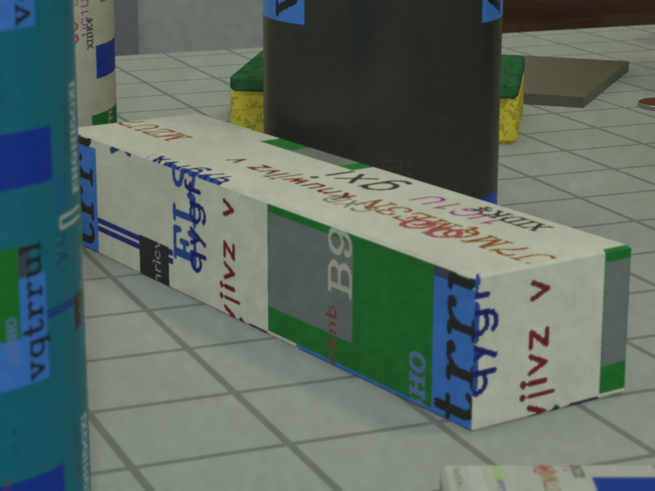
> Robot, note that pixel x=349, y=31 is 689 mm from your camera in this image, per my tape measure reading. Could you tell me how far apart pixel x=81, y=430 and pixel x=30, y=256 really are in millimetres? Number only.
51
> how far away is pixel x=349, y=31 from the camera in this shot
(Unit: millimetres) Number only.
689
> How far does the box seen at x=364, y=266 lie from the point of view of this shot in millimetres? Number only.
549
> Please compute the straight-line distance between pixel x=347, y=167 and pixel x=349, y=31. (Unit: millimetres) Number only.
74
